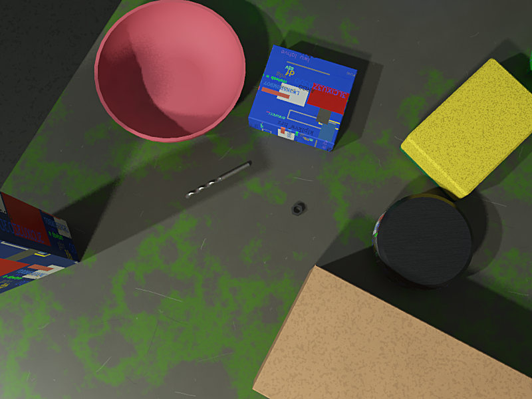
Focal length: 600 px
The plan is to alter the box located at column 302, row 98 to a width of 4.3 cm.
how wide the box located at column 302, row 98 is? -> 8.2 cm.
